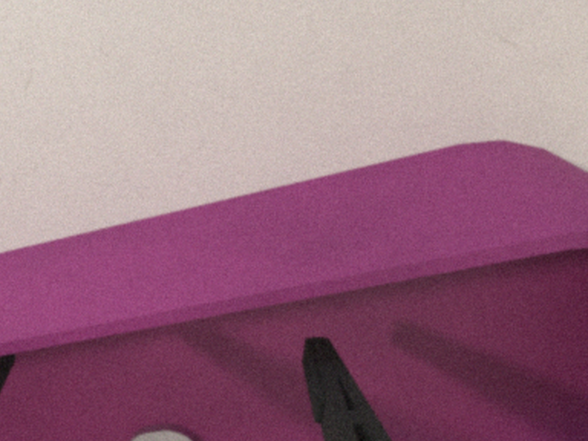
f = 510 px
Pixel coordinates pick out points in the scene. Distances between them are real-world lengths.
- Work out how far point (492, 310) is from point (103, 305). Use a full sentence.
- The vector from point (492, 310) to point (103, 305) has a length of 111 mm.
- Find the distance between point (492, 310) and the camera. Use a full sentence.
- Relative to the camera, point (492, 310) sits at a depth of 158 mm.
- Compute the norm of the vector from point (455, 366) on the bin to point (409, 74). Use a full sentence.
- In the real scene, point (455, 366) on the bin and point (409, 74) are separated by 89 mm, point to point.
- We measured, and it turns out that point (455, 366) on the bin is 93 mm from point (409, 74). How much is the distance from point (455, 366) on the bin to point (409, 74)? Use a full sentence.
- From point (455, 366) on the bin to point (409, 74) it is 93 mm.
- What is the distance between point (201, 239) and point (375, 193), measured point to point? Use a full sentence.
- The straight-line distance between point (201, 239) and point (375, 193) is 44 mm.
